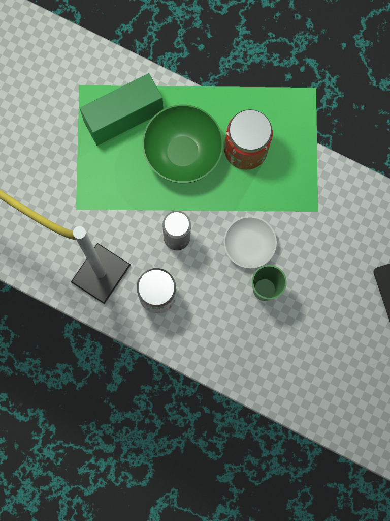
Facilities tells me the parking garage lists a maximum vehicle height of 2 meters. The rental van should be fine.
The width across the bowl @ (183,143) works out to 0.16 meters.
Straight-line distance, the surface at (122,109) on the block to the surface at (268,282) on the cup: 0.44 meters.
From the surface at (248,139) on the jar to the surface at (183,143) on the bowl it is 0.18 meters.
